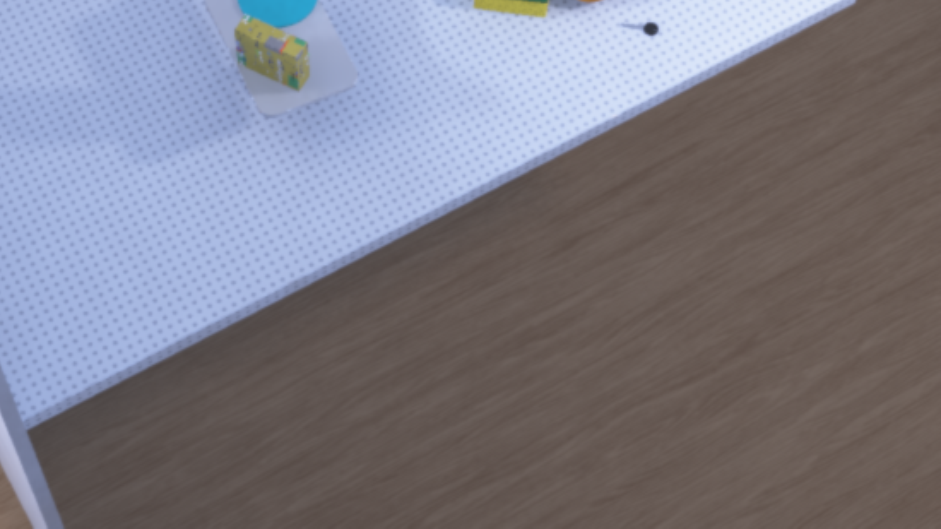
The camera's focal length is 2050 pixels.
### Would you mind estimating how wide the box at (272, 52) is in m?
0.1 m

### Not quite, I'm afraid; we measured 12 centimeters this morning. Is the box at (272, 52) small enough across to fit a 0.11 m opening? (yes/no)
No

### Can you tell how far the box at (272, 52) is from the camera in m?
2.98 m

